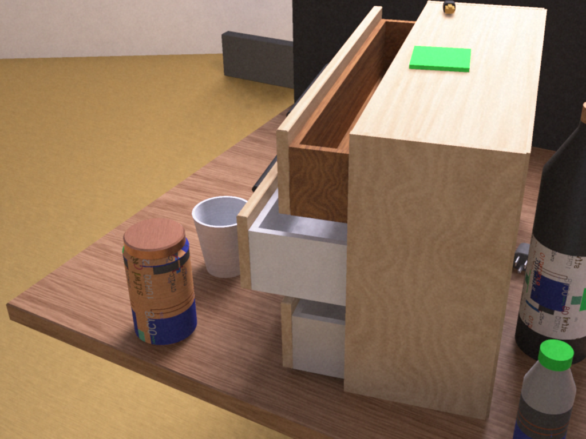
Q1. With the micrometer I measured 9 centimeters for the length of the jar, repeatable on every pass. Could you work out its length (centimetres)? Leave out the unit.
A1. 9

